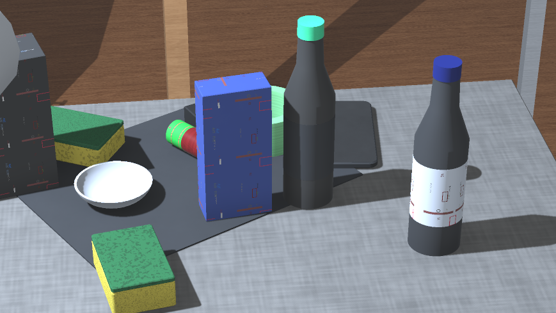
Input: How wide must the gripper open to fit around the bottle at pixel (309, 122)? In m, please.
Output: 0.06
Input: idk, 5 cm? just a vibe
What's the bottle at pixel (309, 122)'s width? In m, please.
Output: 0.06
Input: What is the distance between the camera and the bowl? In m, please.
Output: 1.7
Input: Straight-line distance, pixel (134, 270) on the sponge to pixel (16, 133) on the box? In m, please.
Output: 0.27
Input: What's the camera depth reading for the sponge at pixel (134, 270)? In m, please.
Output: 1.49
